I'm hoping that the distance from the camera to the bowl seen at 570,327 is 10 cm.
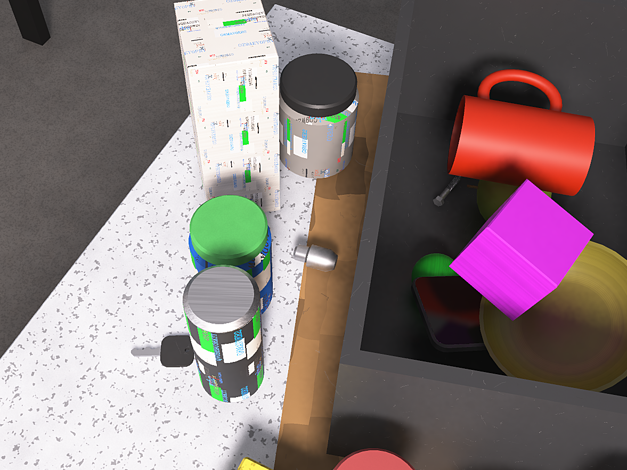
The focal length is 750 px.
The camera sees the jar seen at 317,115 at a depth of 66 cm.
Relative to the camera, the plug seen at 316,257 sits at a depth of 66 cm.
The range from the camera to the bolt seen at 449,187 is 72 cm.
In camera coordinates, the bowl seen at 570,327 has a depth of 57 cm.
